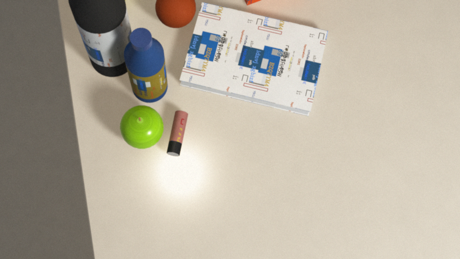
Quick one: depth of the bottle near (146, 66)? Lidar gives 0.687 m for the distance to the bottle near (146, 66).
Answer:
0.687 m.
